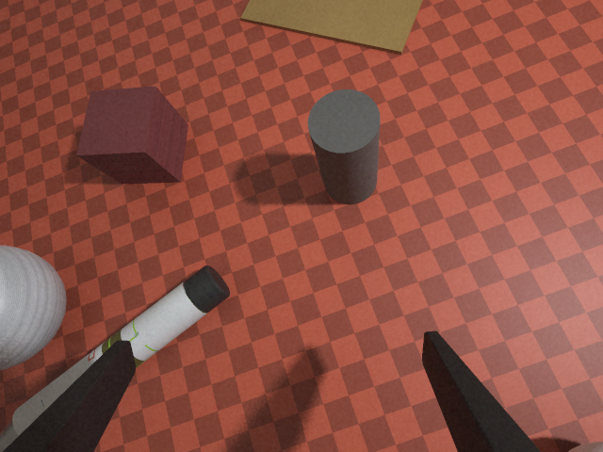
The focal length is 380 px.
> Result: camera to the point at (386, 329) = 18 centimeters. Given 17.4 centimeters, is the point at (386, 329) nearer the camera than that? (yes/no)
no
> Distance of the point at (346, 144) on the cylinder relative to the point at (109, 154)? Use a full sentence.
The vector from the point at (346, 144) on the cylinder to the point at (109, 154) has a length of 12.1 centimeters.
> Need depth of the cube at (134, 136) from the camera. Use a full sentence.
The z-distance from the camera to the cube at (134, 136) is 19 centimeters.
